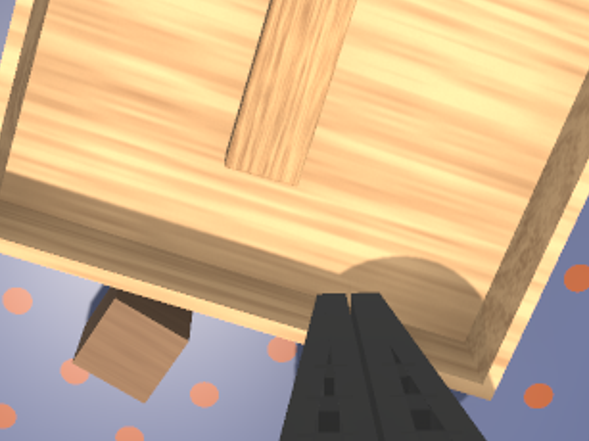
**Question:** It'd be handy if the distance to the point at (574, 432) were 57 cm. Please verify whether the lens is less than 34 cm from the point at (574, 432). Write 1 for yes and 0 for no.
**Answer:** 0

